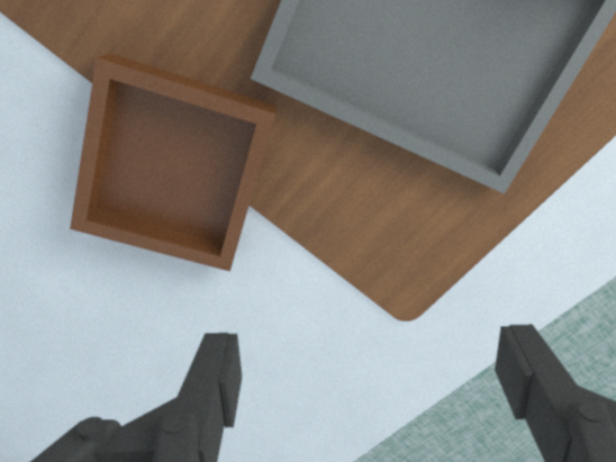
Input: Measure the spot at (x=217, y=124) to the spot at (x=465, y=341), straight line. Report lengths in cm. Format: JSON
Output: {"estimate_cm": 21}
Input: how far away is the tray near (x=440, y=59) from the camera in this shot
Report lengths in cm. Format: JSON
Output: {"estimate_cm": 30.4}
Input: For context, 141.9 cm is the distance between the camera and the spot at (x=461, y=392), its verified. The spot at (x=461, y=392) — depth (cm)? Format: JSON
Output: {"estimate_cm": 141.9}
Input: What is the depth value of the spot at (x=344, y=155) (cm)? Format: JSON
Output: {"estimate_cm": 32.9}
